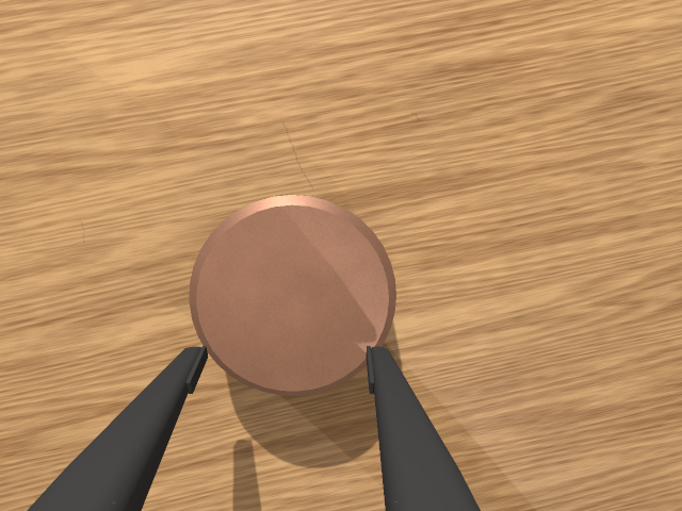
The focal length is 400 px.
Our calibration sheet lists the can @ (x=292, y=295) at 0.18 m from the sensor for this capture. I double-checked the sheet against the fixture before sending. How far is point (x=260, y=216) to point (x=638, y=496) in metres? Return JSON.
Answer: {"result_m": 0.29}
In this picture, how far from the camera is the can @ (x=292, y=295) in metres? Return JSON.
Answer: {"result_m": 0.18}
